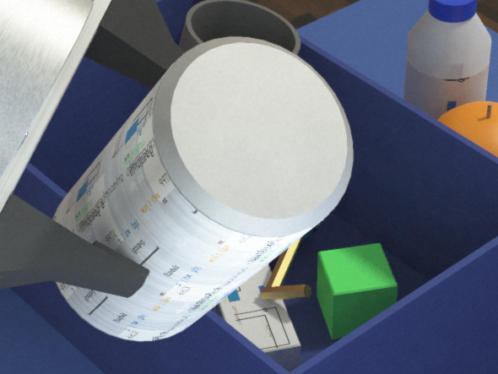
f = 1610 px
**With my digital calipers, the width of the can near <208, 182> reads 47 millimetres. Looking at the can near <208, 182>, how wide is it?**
47 millimetres

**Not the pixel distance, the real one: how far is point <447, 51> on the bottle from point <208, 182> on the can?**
~434 millimetres

